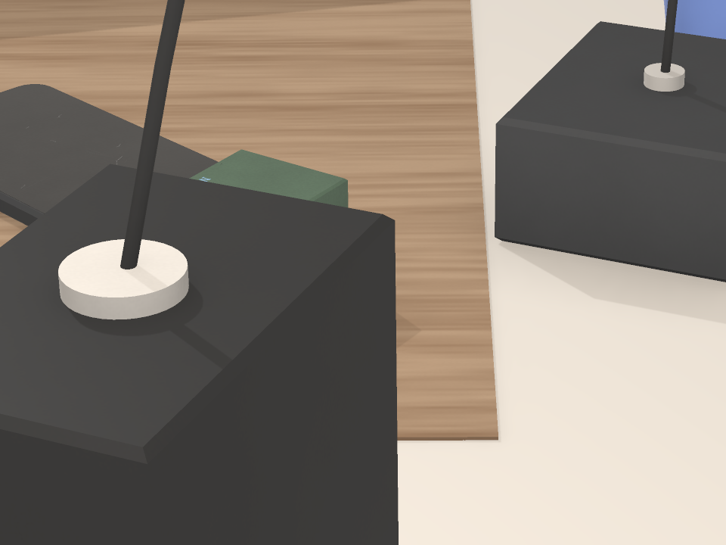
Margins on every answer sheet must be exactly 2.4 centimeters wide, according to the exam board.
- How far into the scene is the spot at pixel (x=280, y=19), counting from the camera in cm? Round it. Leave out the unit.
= 101
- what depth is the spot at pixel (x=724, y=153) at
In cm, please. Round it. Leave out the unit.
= 77
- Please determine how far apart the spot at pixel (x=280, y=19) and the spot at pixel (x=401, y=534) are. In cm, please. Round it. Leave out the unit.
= 40
